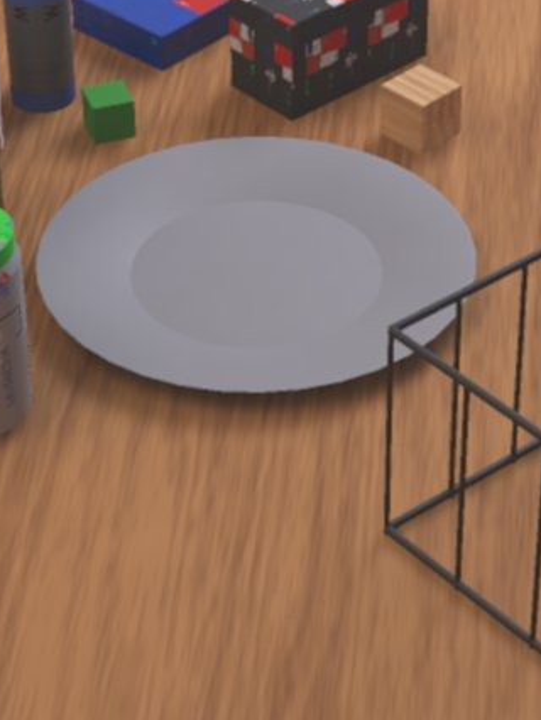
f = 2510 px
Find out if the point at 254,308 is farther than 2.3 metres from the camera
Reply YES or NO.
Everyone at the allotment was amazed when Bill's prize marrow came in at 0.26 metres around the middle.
NO
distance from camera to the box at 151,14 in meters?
1.7 metres
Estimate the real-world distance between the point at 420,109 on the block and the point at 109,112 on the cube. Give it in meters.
0.2 metres
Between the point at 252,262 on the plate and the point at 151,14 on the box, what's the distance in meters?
0.3 metres
